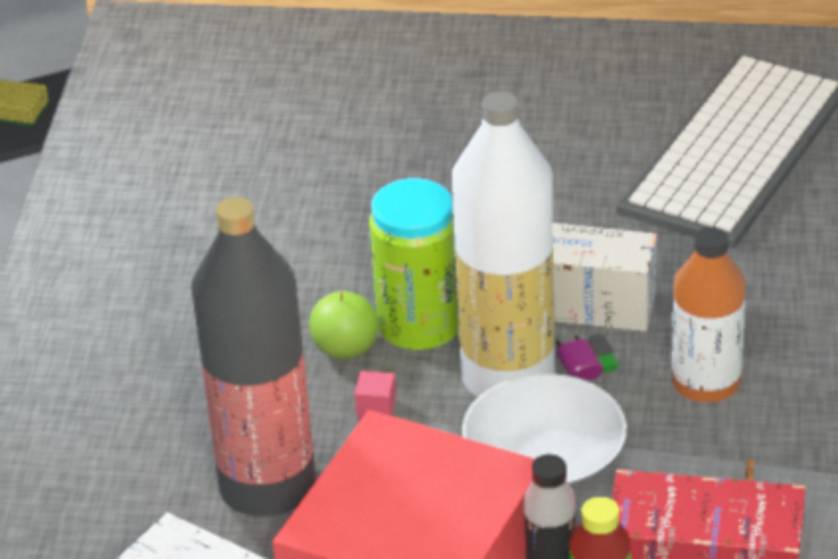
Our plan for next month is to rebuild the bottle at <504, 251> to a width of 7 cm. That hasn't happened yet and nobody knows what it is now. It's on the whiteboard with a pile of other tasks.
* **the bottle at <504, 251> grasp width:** 8 cm
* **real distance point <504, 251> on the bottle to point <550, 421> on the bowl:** 18 cm
